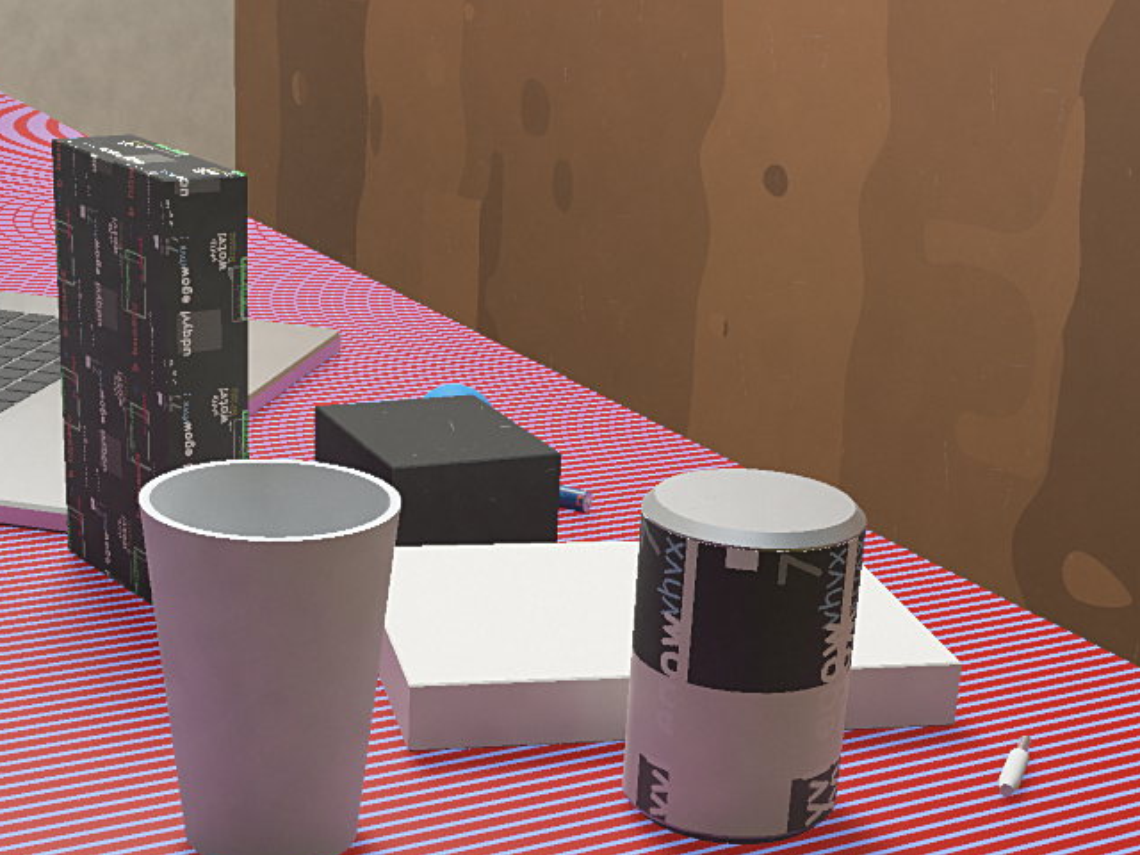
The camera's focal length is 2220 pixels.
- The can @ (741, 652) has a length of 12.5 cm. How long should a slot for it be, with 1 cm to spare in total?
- 13.5 cm
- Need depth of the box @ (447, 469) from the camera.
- 95.6 cm
